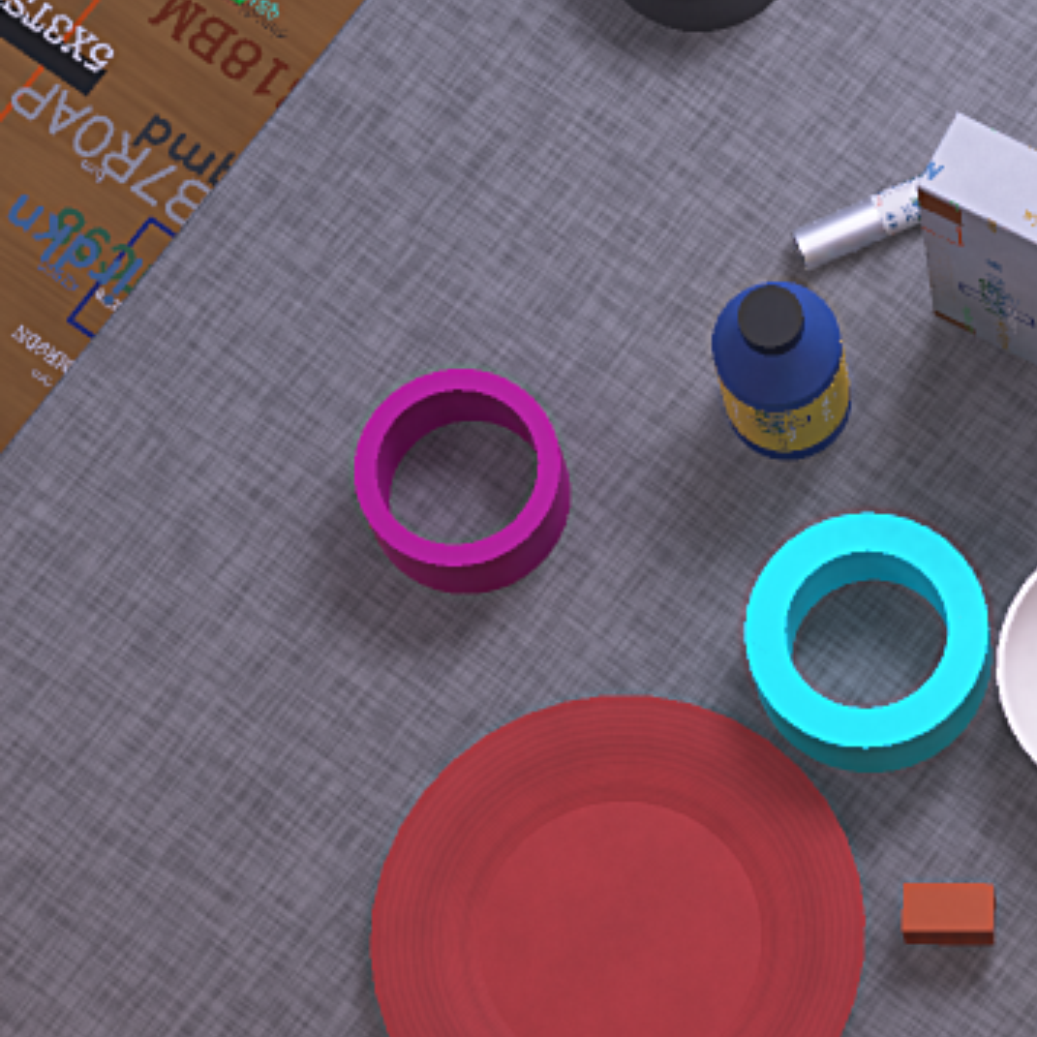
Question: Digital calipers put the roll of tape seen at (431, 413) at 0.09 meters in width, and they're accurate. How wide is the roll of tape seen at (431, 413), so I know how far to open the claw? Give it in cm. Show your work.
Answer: Real size ~ 9.0 cm (given)
There's nothing to calculate: the width is 9.0 cm.
